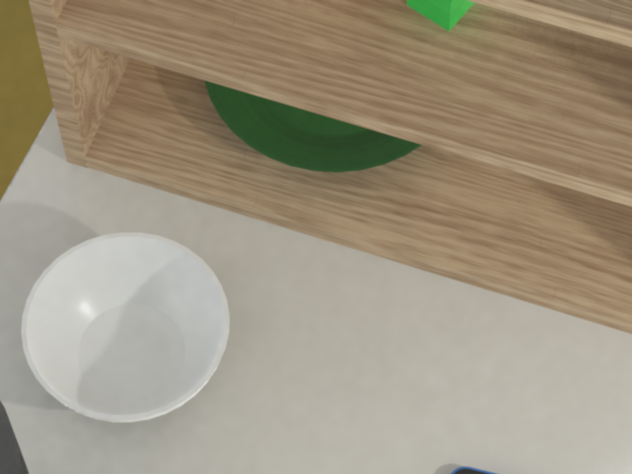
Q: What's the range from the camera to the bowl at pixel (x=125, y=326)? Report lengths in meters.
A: 1.31 m.
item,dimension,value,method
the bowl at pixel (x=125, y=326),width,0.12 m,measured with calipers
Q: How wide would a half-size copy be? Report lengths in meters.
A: 0.06 m.
